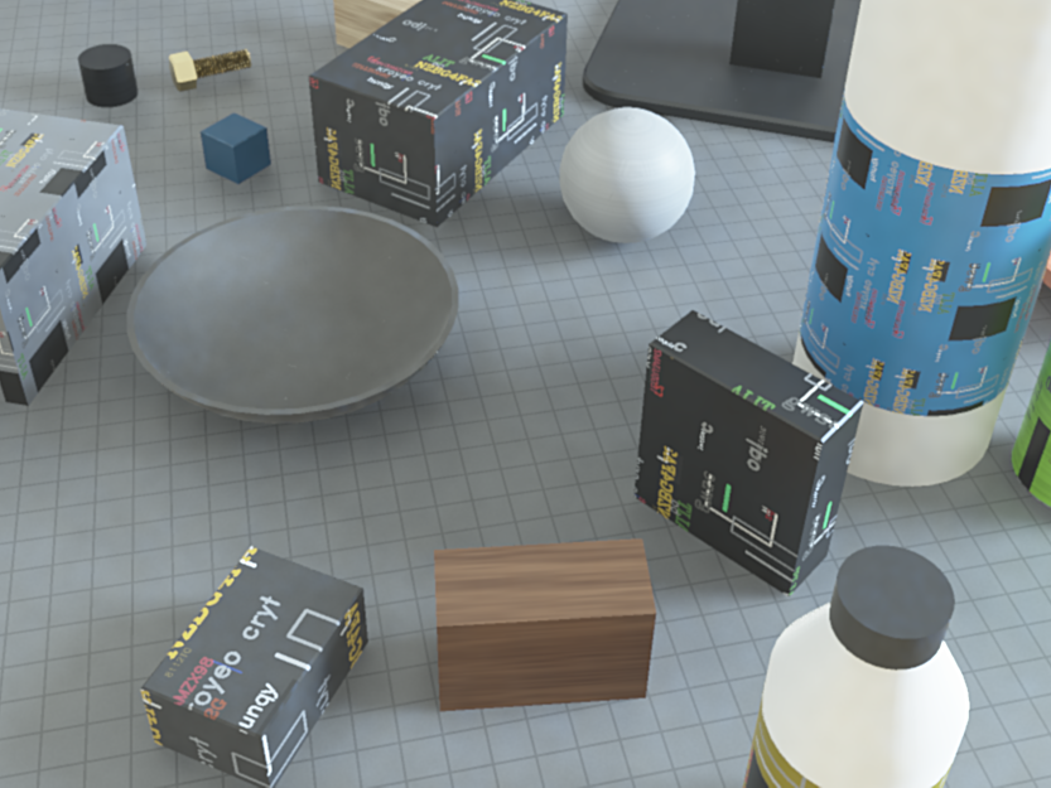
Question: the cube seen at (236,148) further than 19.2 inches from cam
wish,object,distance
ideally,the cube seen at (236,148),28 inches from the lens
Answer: Yes

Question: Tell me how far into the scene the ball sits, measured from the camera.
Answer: Roughly 25.1 inches

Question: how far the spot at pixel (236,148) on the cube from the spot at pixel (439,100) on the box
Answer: Roughly 4.6 inches

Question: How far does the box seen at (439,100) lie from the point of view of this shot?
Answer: Roughly 26 inches

